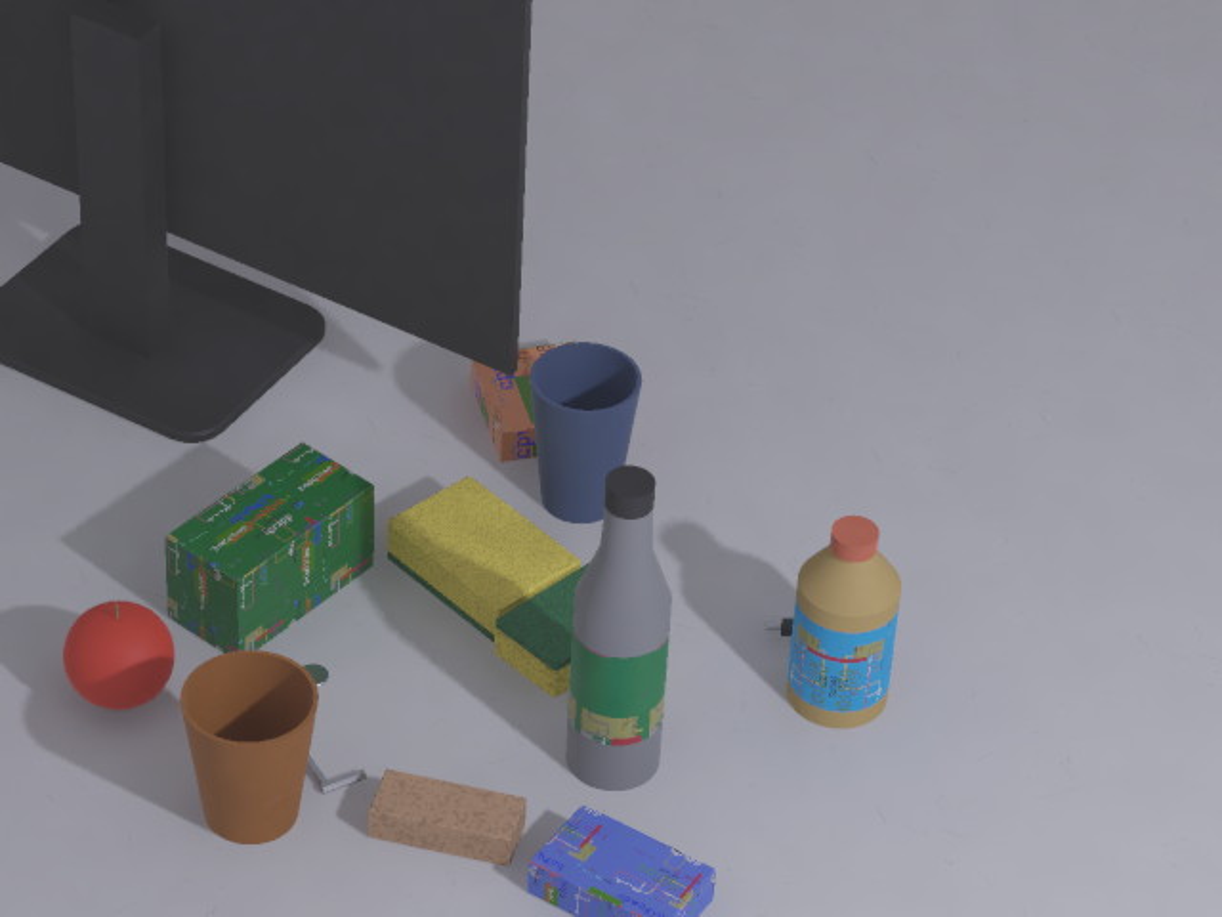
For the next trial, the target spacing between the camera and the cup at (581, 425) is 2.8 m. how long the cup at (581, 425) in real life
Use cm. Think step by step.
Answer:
Depth ~ 269.3 cm
Edges: (586, 342), (586, 522)
Span in pixels = 522 - 342 = 180 px
Focal length ~ 4000 px
True span = depth * span in pixels / focal length = 269.3 * 180 / 4000 = 12.1 cm
